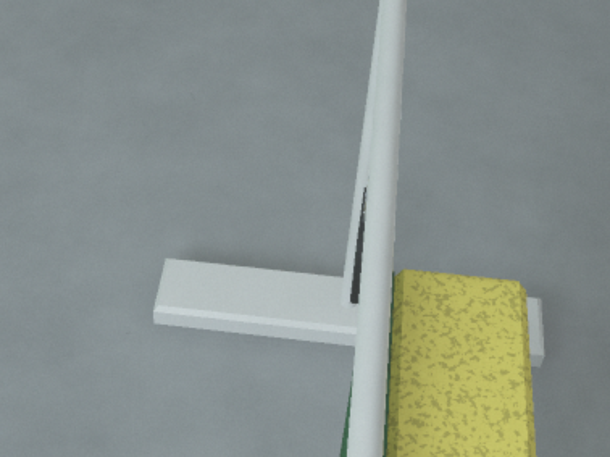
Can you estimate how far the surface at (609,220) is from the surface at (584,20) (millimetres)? About 154 millimetres, straight-line.
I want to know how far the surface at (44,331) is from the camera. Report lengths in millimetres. 442 millimetres from the camera.
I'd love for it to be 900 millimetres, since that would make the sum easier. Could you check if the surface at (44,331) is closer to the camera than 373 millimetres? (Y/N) N
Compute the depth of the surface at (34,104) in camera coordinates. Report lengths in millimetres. It's 540 millimetres away.
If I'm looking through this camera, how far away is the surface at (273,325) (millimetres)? 440 millimetres or so.
